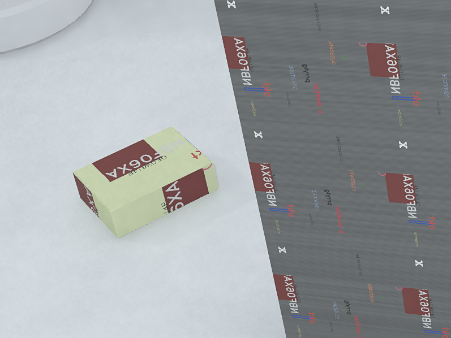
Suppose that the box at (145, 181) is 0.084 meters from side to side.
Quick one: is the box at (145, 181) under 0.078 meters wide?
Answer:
No
